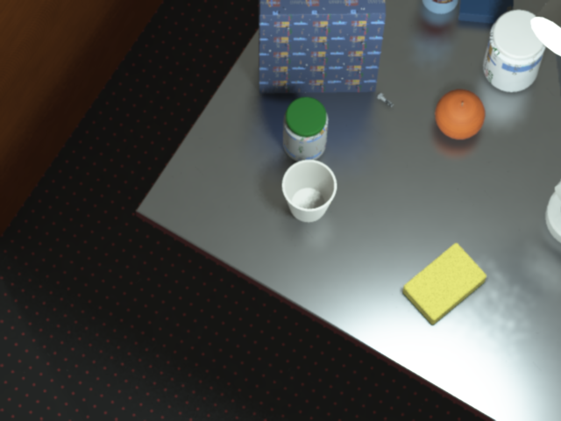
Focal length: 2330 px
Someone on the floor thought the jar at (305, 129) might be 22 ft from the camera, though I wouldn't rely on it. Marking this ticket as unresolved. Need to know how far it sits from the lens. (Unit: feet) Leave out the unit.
12
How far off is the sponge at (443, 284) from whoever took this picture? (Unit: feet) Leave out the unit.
12
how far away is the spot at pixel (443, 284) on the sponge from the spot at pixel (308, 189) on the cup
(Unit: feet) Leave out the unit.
1
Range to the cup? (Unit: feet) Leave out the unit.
12
